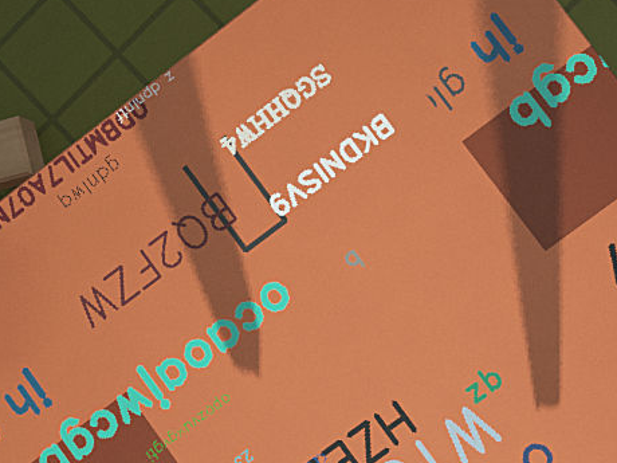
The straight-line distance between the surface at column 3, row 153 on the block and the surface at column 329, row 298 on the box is 17 centimeters.
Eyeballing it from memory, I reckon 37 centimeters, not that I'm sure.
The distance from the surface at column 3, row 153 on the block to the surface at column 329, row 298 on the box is 17 centimeters.
